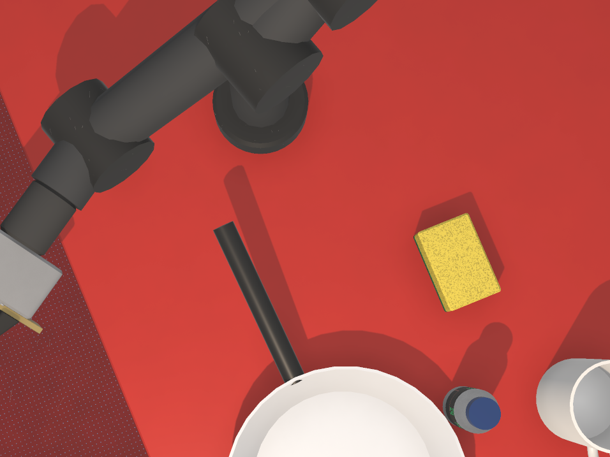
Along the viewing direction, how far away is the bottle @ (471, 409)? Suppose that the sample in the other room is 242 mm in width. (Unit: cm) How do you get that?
True span ~ 4.1 cm
Edge pixels: (466, 430), (477, 389)
Span in the image = sqrt((477 - 466)**2 + (430 - 389)**2) = 42 px
Focal length ~ 840 px
Distance from the camera = focal length * true span / span in the image = 840 * 4.1 / 42 = 82.0 cm
